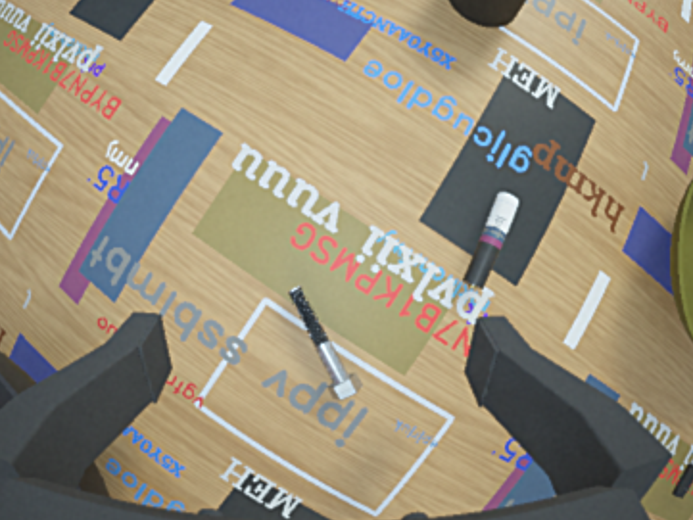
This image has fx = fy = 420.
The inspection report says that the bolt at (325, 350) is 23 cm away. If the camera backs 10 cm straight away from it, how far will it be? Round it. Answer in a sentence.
Going by the figure you gave, it's 33 cm.

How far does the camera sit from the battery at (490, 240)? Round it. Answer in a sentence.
It's 23 cm away.

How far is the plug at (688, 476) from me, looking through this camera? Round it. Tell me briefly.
24 cm from the camera.

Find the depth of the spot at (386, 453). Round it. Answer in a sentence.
The depth is 24 cm.

